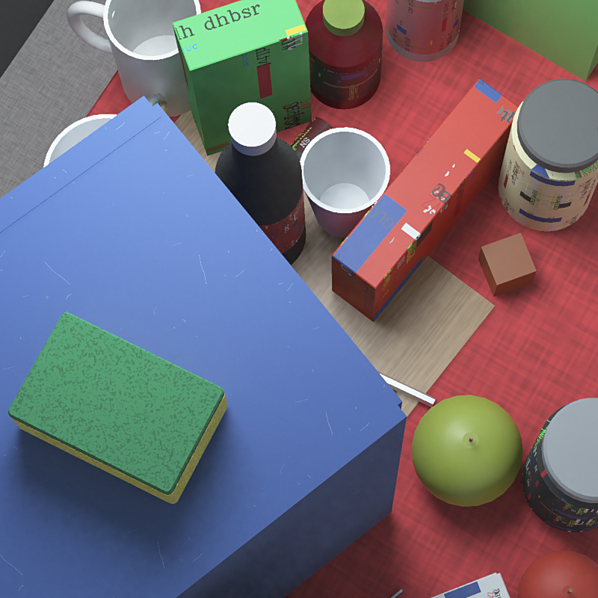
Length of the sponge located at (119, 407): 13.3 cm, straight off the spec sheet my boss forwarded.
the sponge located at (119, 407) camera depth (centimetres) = 126.4
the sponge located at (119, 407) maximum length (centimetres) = 13.3
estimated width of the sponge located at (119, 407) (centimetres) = 8.7
